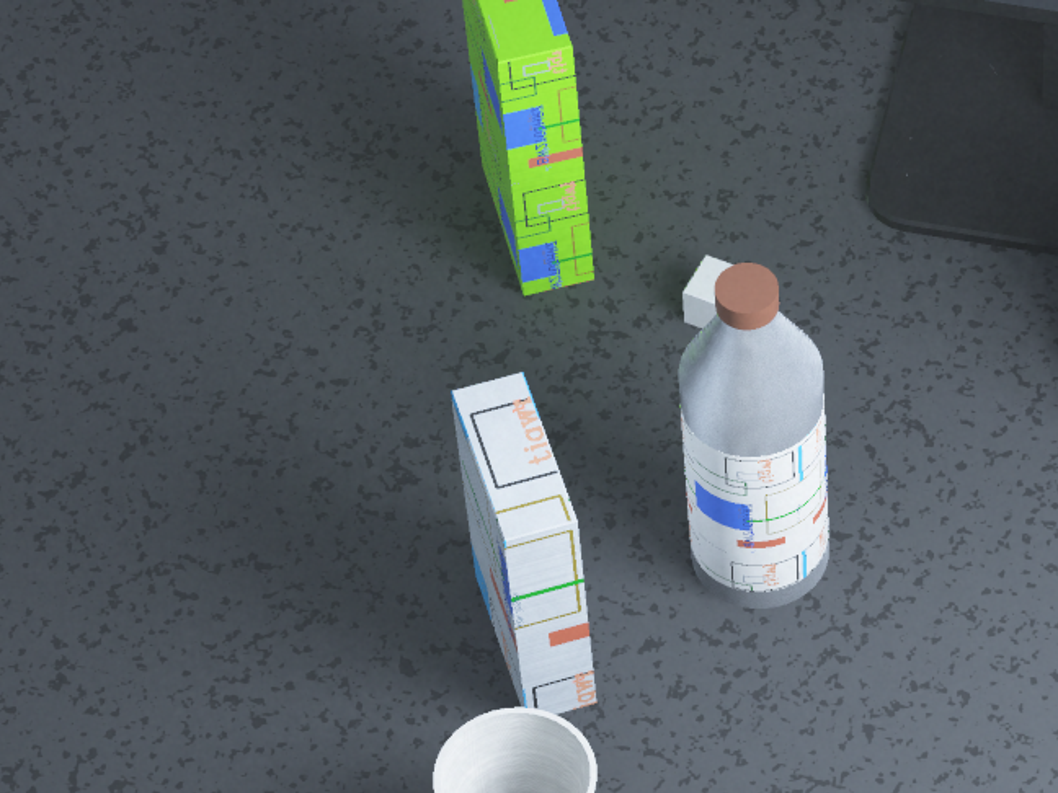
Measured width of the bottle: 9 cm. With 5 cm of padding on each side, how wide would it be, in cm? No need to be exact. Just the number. 19
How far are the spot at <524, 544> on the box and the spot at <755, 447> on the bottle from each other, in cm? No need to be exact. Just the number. 16
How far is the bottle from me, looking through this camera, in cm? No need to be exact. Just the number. 310
